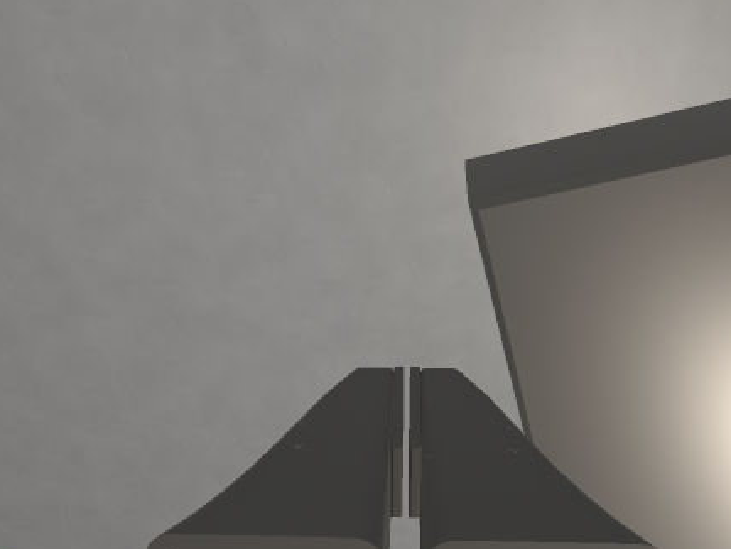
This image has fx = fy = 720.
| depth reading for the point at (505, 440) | 127 millimeters |
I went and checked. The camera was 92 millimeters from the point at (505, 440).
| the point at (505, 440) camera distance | 92 millimeters |
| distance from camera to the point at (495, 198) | 117 millimeters |
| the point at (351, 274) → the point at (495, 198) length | 642 millimeters |
